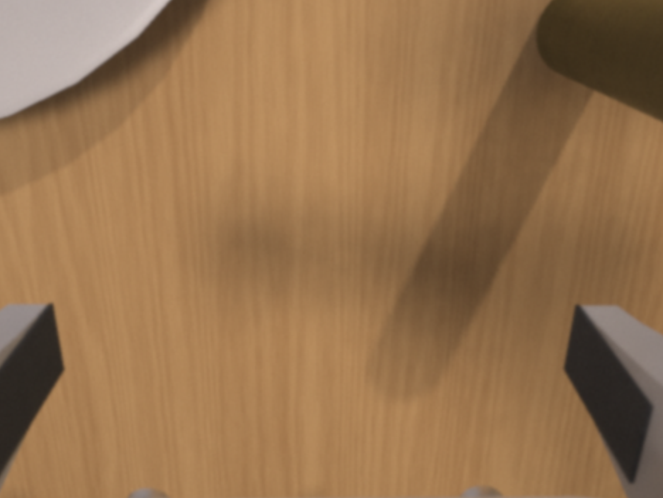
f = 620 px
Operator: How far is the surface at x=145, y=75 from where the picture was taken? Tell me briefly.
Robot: 0.175 meters or so.
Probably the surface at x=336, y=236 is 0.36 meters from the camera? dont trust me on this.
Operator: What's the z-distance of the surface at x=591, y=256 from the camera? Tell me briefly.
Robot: Looks like 0.204 meters.
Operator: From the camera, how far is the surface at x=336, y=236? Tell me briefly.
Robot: 0.198 meters or so.
